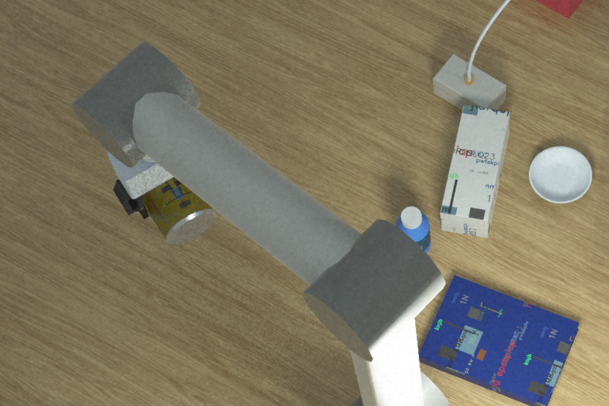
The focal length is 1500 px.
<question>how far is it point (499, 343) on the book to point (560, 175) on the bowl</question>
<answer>Around 30cm.</answer>
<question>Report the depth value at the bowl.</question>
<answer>Around 229cm.</answer>
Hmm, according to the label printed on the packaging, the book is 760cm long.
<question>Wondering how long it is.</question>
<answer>I think there's been a mix-up: it looks like 20cm, not 760cm.</answer>
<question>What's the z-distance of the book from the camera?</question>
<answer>Around 215cm.</answer>
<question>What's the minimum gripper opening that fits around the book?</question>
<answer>Around 14cm.</answer>
